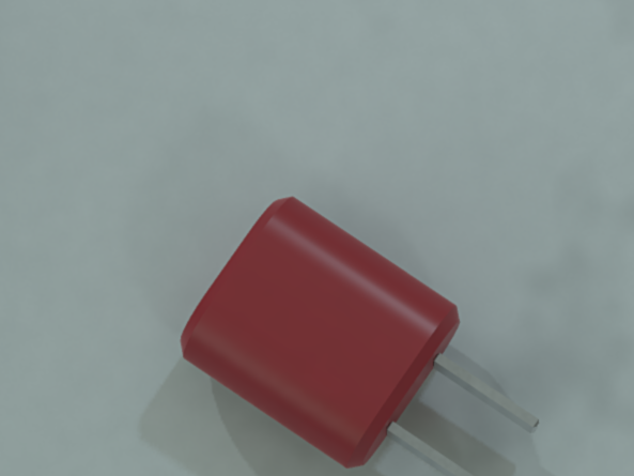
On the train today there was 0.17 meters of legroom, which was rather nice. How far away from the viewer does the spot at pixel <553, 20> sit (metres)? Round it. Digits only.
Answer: 0.54
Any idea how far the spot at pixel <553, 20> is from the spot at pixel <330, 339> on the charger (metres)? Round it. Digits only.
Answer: 0.07
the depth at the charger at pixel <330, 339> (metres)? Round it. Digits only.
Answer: 0.51
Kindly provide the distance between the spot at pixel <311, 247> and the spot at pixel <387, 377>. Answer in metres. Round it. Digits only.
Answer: 0.02
